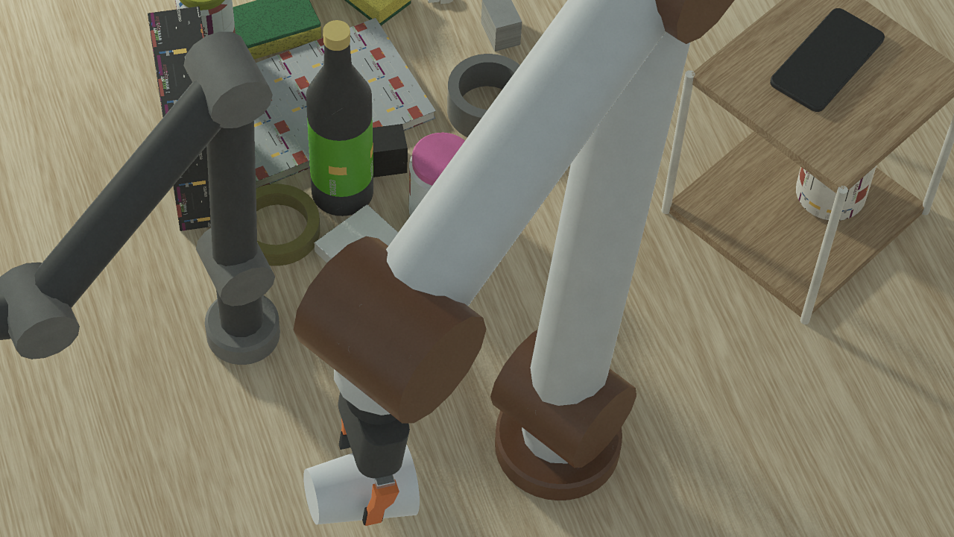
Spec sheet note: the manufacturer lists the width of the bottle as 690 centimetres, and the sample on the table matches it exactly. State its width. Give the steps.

690 centimetres can't be right, so I'll go by the picture.
Distance from the camera ≈ 247.3 cm
Endpoints: (307, 119), (372, 117)
Size in pixels = √((372 − 307)² + (119 − 117)²) = 65 px
Focal length ≈ 2140 px
True size = distance from the camera × size in pixels ÷ focal length = 247.3 × 65 ÷ 2140 = 7.5 cm
